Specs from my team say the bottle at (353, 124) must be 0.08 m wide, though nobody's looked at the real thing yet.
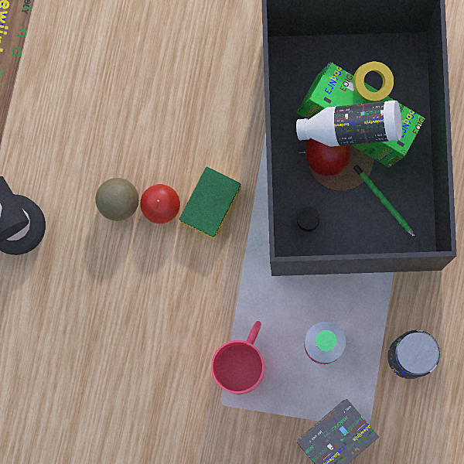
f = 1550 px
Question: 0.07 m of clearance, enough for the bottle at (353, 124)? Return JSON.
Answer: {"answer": true}

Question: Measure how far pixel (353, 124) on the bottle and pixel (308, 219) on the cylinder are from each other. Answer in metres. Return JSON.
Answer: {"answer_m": 0.22}

